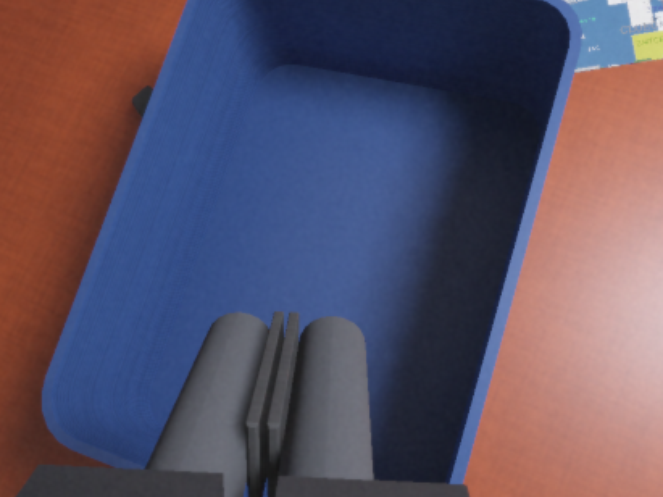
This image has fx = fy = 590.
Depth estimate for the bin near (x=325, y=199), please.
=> Roughly 30.4 cm.
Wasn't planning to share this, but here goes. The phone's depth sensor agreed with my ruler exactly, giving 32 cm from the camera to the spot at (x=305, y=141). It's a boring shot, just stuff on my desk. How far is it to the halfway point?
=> 16 cm.
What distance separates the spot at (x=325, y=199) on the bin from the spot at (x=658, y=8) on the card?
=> Roughly 19 cm.
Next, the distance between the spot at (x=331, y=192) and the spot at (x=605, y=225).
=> Roughly 13.3 cm.
